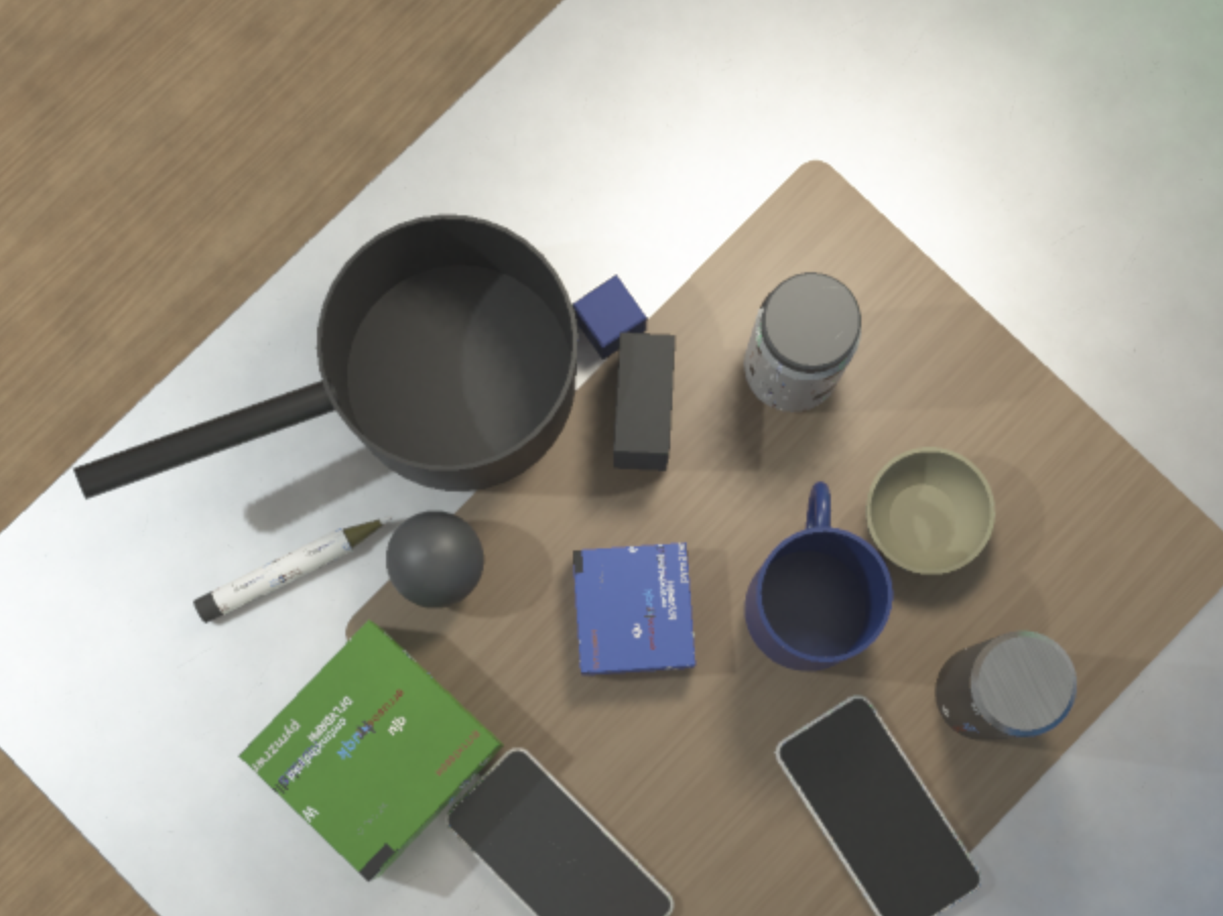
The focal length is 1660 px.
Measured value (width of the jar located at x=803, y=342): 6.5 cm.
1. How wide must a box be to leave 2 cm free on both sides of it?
10.5 cm
